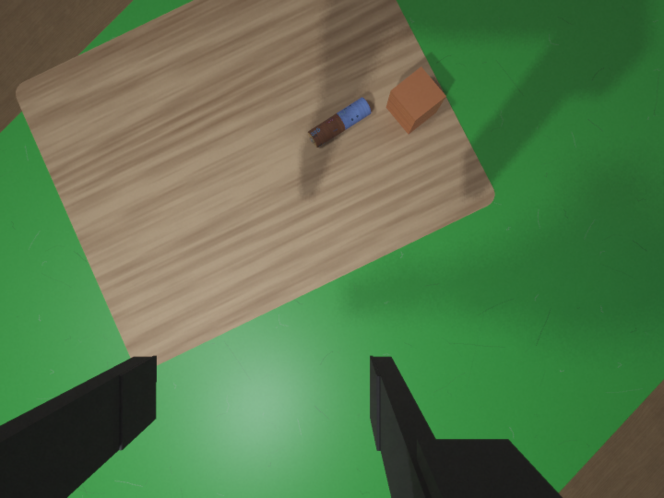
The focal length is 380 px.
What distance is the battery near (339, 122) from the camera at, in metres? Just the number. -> 0.286
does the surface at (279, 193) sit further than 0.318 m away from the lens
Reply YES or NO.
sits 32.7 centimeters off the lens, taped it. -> YES
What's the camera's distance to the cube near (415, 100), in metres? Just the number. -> 0.297
